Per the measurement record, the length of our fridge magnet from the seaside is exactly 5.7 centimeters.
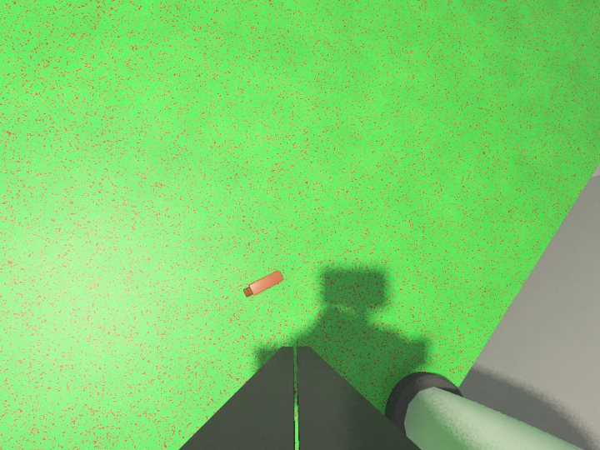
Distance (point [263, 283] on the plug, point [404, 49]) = 34.3 centimeters
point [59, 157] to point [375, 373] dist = 36.6 centimeters
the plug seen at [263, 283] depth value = 36.5 centimeters
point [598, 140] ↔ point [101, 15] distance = 67.1 centimeters
